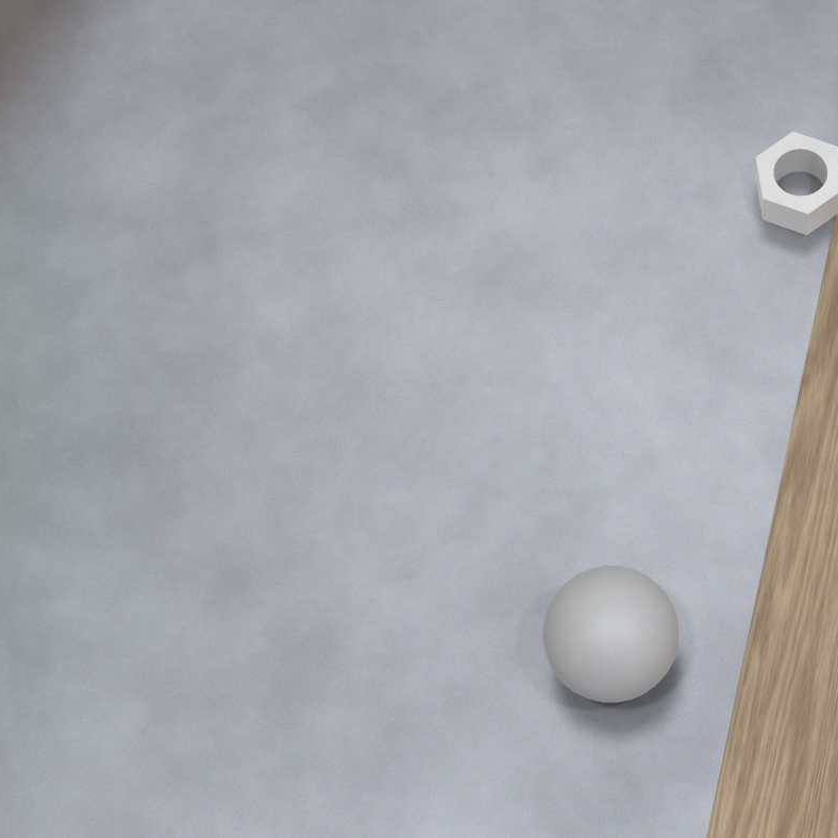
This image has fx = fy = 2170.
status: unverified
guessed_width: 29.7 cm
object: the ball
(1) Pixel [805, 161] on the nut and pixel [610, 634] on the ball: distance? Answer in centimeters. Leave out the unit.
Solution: 26.4
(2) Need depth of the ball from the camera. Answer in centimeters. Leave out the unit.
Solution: 87.3
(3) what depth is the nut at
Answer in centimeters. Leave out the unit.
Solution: 101.3
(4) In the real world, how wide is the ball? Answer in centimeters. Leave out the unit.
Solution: 5.5
